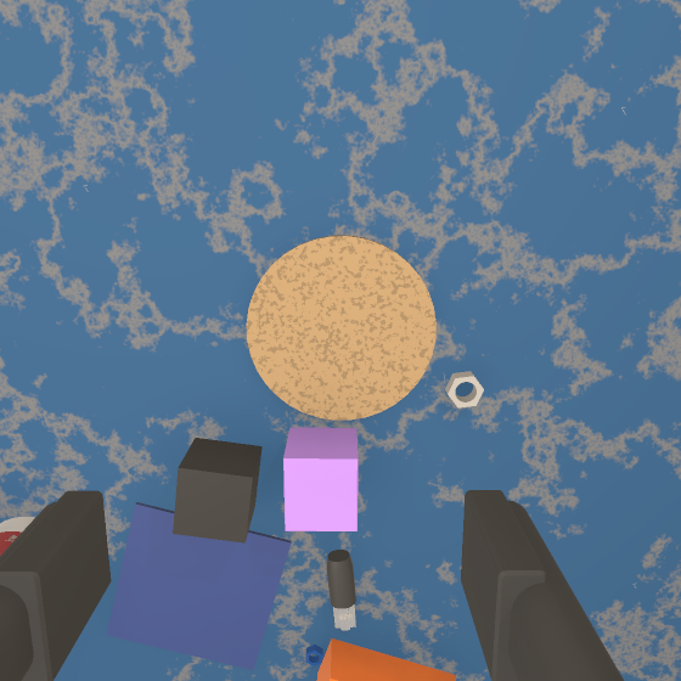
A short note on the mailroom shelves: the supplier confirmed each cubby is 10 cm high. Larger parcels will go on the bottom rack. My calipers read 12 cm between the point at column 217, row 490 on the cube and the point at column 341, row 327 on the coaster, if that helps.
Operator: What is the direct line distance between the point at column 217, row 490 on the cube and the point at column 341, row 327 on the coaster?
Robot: 12 cm
